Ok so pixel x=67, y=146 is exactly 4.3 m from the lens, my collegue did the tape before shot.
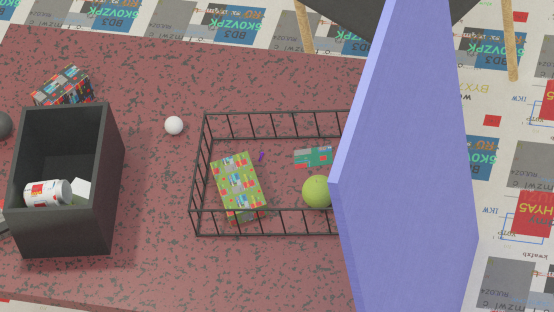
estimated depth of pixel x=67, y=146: 4.3 m.
